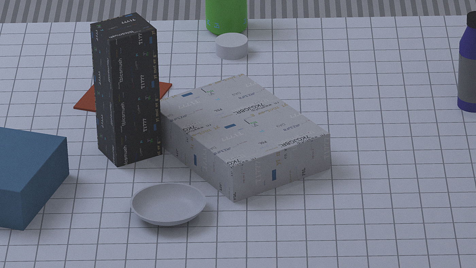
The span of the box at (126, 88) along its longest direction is 20 centimeters.
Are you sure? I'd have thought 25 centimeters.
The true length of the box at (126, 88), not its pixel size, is 20 centimeters.
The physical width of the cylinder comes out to 5 centimeters.
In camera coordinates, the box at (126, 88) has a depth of 267 centimeters.
